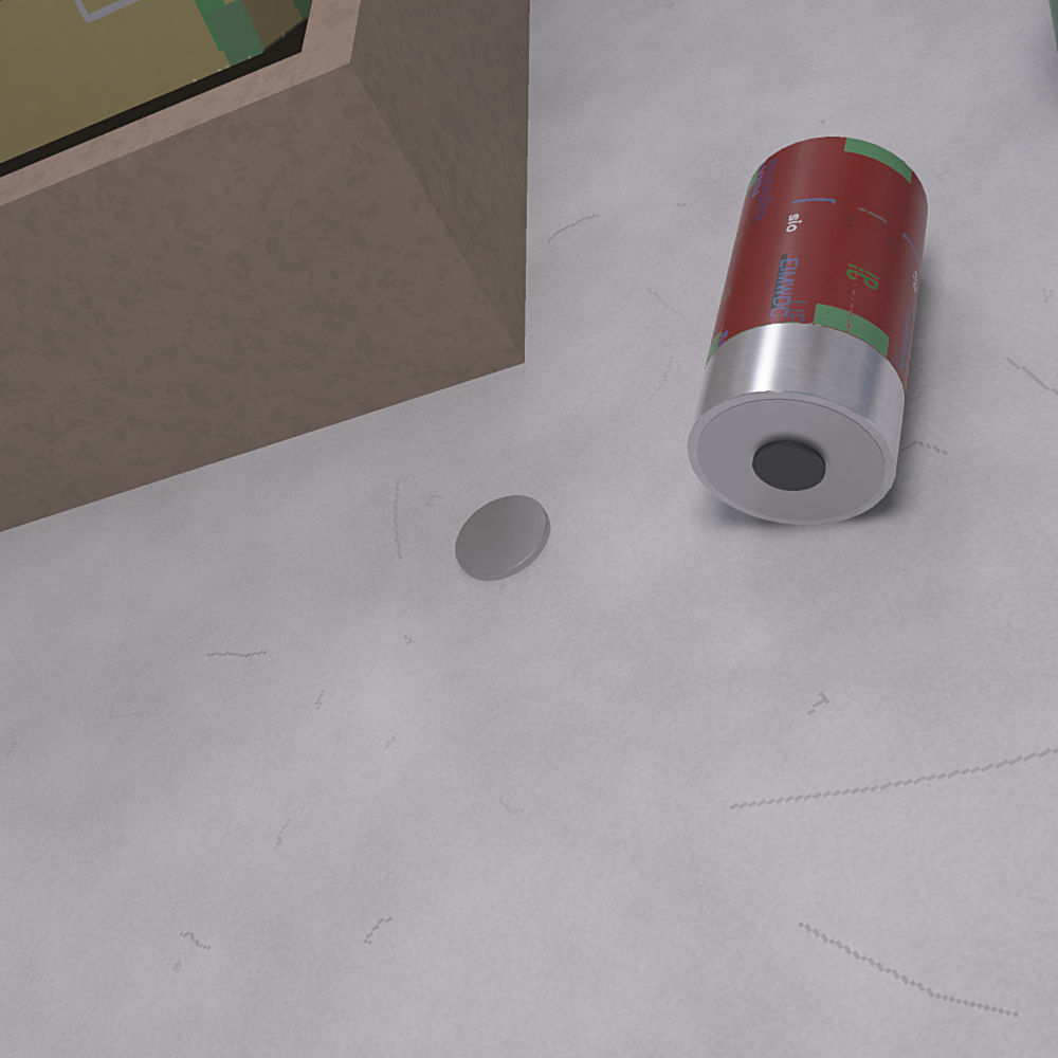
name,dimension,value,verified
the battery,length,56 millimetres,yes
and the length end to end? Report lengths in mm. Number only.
56

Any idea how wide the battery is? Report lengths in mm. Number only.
26

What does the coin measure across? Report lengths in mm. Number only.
15

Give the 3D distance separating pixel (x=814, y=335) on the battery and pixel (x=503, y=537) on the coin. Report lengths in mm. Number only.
60

